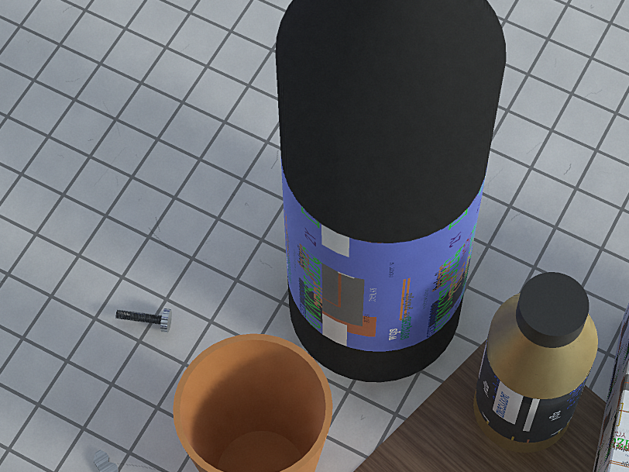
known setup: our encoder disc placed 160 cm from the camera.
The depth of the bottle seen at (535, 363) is 69 cm.
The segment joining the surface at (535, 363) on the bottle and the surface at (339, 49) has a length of 19 cm.
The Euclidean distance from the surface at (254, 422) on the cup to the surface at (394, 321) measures 9 cm.
